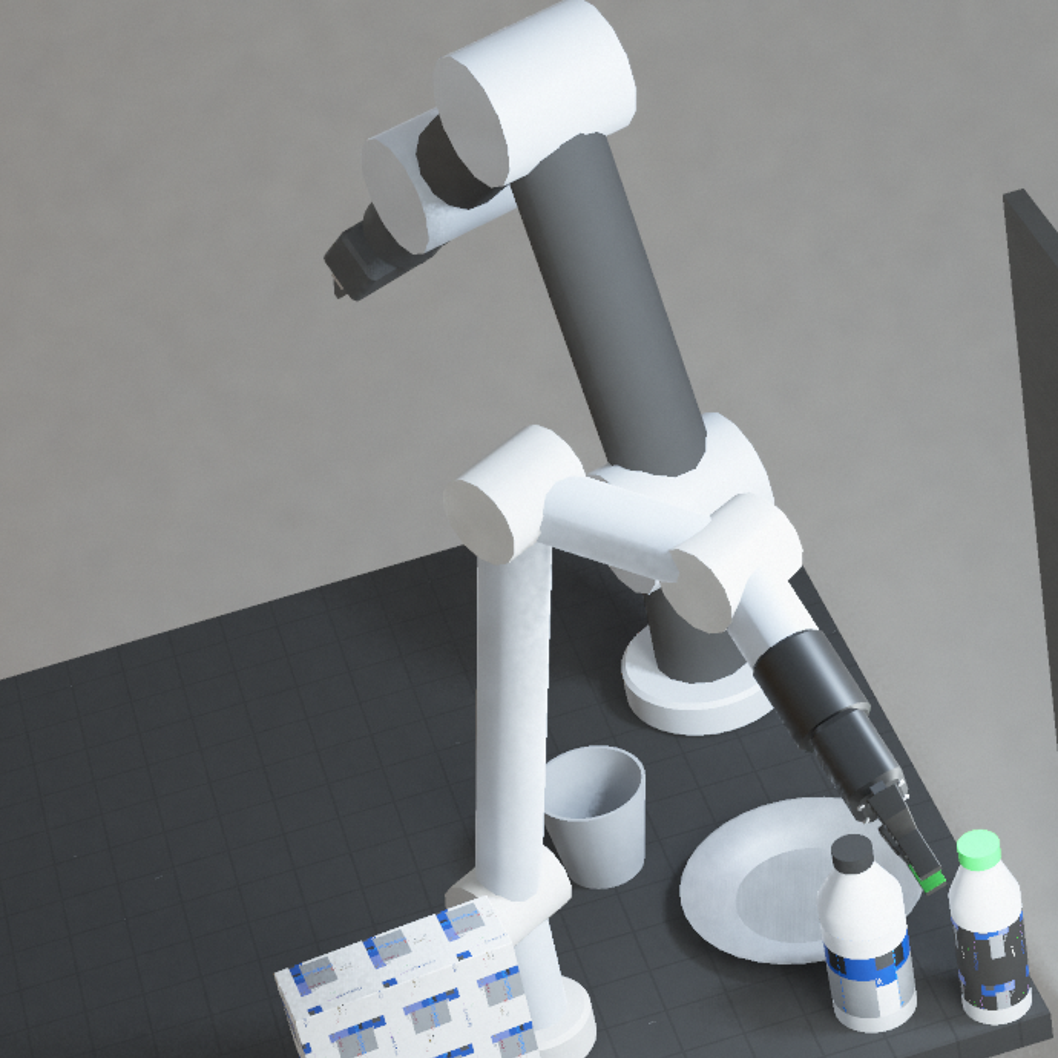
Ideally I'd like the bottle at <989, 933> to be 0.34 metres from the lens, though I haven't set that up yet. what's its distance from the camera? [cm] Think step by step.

True size: about 4.9 cm
Edges: (954, 931), (1022, 923)
Size in pixels = sqrt((1022 - 954)^2 + (931 - 923)^2) = 68 px
Focal length: about 3380 px
Depth = focal length * true size / size in pixels = 3380 * 4.9 / 68 = 243.6 cm
